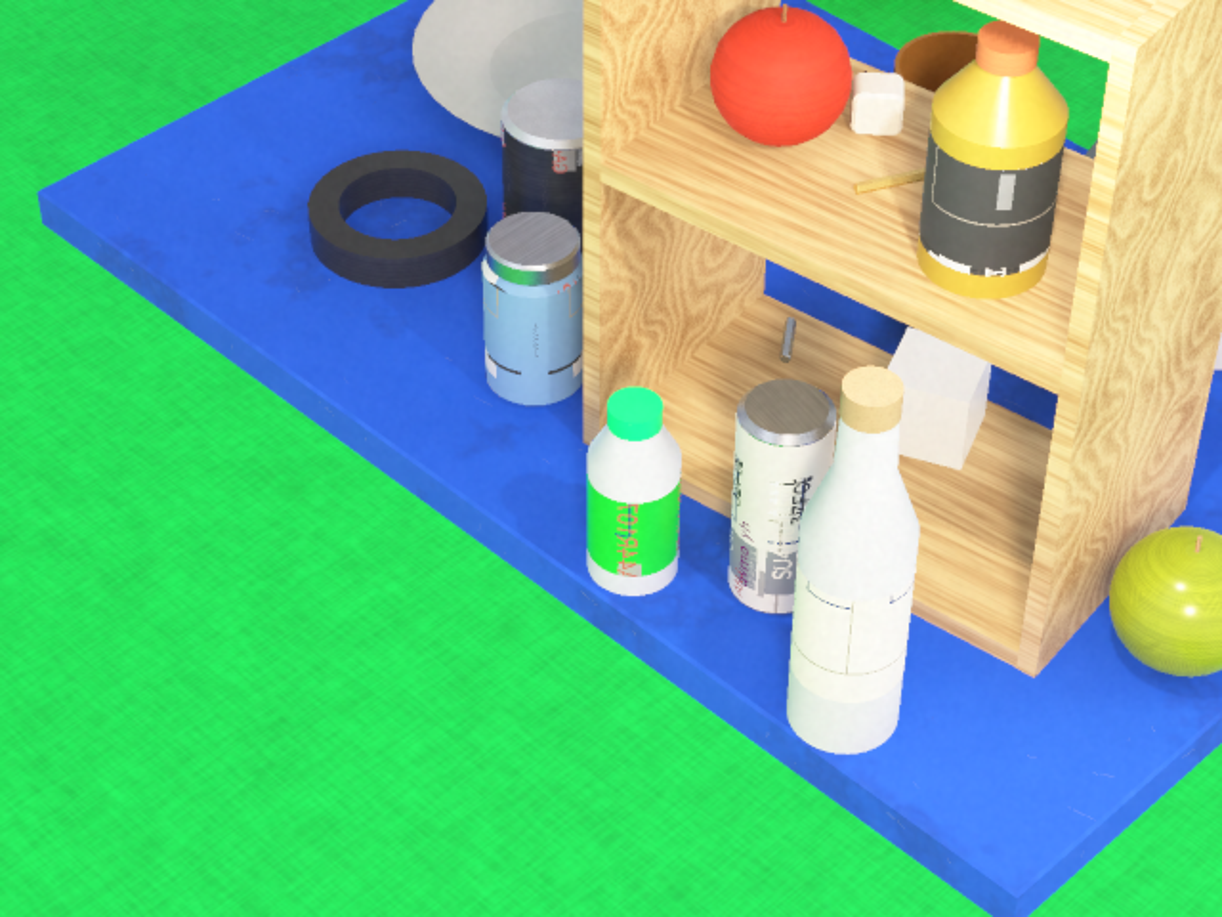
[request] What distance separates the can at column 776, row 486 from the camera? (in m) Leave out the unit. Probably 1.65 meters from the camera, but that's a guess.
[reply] 1.45
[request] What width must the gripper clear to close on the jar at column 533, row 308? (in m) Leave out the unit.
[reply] 0.06
